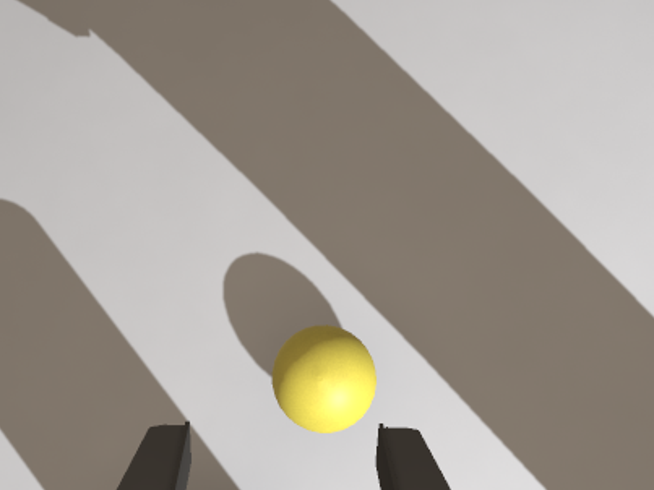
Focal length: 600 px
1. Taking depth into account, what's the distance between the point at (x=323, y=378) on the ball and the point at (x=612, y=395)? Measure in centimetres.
~12.5 cm
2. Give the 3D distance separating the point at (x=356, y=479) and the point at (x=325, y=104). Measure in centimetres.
~17.4 cm
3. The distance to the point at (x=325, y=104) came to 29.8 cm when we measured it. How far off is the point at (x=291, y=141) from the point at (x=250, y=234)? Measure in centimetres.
~5.1 cm
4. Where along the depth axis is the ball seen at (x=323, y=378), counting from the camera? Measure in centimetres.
~23 cm
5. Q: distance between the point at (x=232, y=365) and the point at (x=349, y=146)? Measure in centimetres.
~11.8 cm
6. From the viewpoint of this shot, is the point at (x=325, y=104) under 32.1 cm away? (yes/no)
yes
